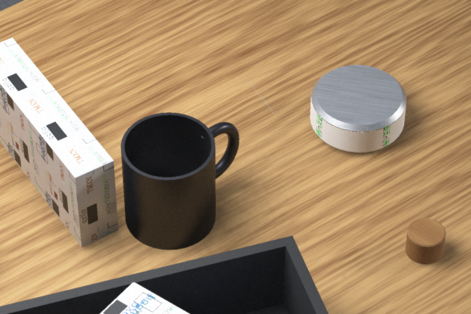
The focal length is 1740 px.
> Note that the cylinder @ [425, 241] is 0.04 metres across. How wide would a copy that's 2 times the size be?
0.08 metres
